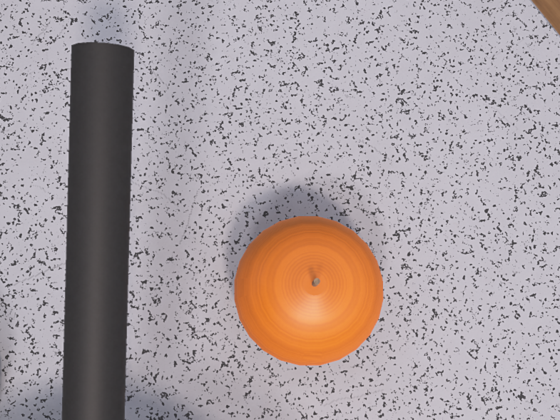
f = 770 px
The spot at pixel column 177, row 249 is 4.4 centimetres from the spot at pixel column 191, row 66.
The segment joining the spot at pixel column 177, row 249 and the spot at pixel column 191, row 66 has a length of 4.4 centimetres.
